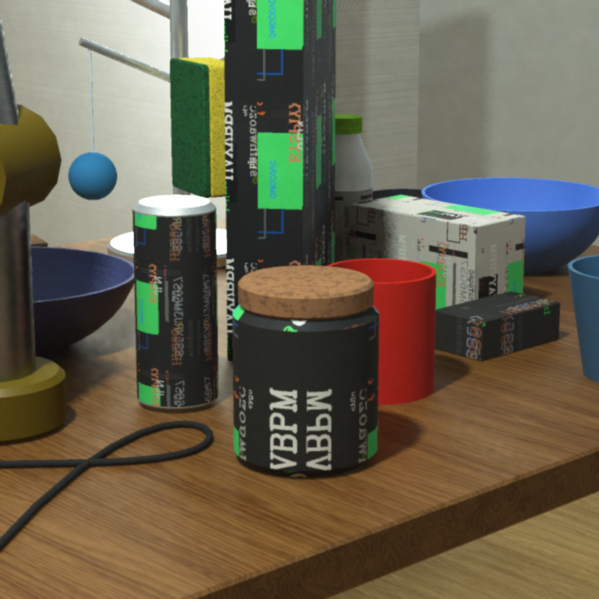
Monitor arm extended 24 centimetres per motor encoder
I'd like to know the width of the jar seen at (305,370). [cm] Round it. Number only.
8
